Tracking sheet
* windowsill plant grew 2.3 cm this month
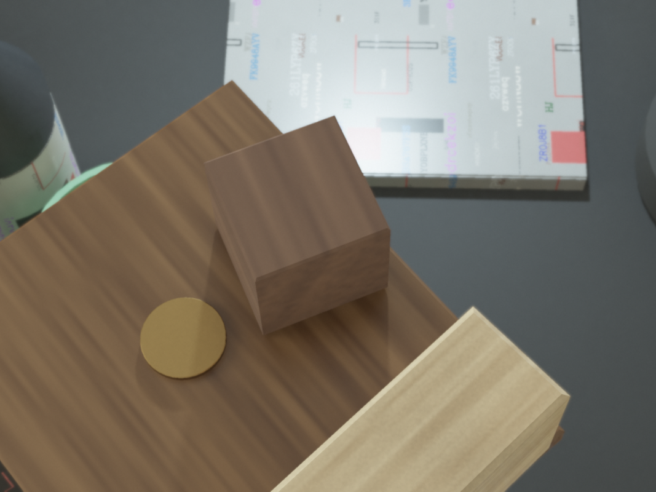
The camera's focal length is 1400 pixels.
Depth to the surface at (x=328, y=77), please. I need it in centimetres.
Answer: Approx. 69.8 cm.
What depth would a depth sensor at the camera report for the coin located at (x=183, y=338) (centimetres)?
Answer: Approx. 32.8 cm.
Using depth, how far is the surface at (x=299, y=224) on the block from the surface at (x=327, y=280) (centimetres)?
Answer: Approx. 1.7 cm.
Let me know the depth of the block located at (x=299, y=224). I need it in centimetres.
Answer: Approx. 30.7 cm.
